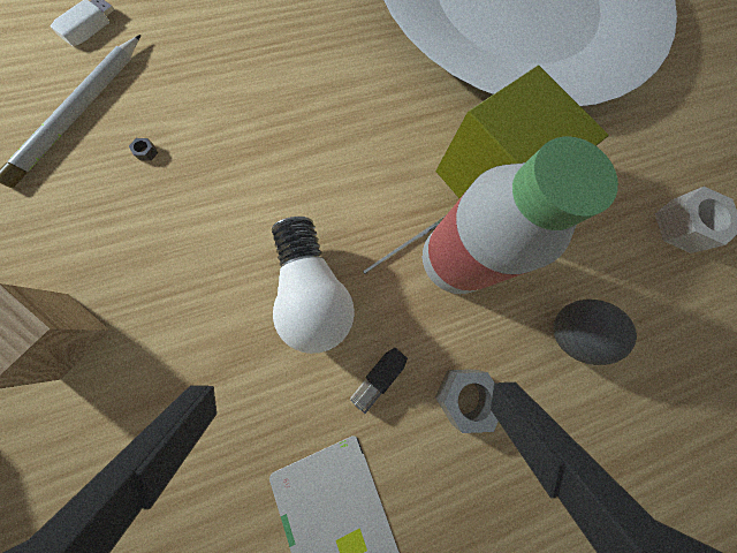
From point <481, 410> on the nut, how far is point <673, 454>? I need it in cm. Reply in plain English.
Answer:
From point <481, 410> on the nut to point <673, 454> it is 13.3 cm.
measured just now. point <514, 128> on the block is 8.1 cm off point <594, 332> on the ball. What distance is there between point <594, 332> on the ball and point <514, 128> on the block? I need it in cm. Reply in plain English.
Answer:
The segment joining point <594, 332> on the ball and point <514, 128> on the block has a length of 8.1 cm.
